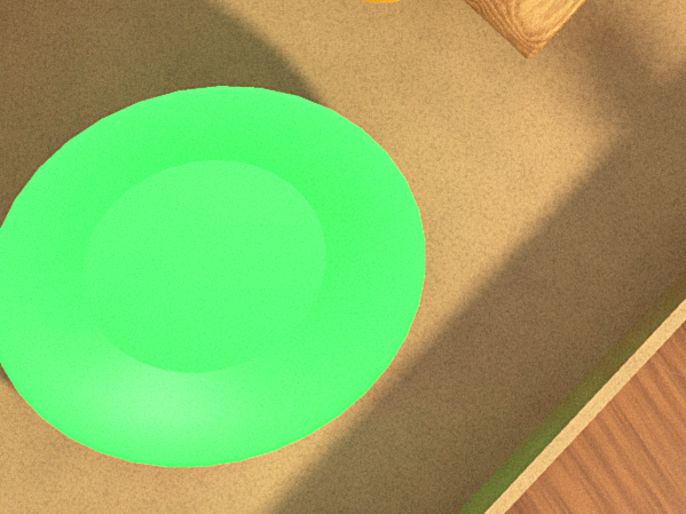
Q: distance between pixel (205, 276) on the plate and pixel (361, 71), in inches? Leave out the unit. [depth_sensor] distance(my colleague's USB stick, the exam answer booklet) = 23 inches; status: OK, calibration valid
4.2
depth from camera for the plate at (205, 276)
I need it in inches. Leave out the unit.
30.9
